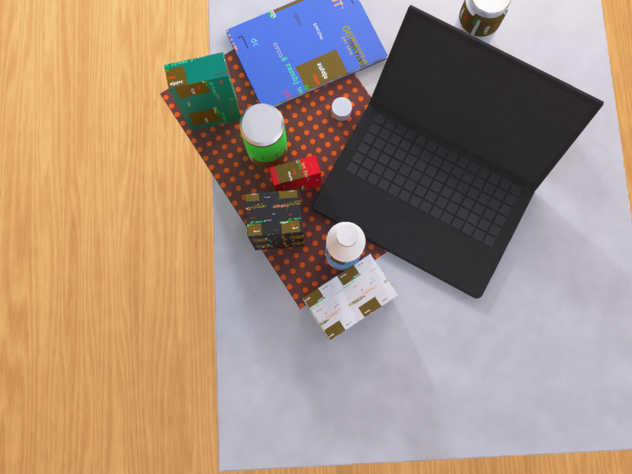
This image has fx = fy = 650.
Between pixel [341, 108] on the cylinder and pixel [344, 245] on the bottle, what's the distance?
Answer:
~28.5 cm
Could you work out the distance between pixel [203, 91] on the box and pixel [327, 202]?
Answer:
~26 cm
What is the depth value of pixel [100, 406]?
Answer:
~184.7 cm
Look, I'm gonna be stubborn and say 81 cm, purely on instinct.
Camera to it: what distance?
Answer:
~184.7 cm
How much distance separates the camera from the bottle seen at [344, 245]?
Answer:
~88.7 cm
